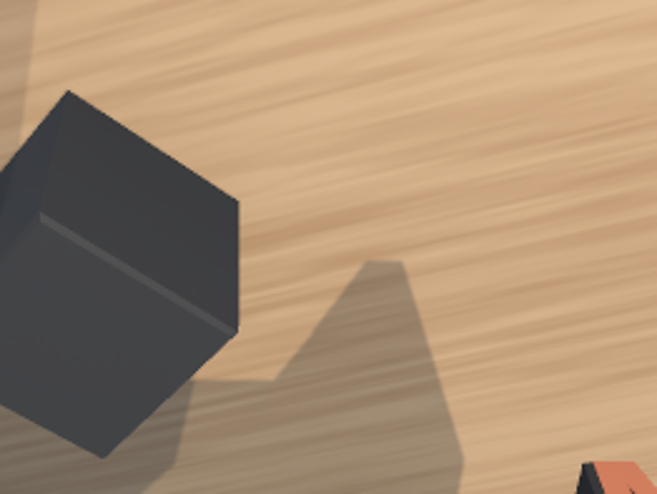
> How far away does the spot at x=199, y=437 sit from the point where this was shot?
Approx. 19 cm.
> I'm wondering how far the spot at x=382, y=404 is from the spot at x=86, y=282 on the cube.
Approx. 7 cm.
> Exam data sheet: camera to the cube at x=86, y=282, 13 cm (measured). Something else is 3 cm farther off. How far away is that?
16 cm.
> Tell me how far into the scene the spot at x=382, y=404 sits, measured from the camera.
Approx. 18 cm.
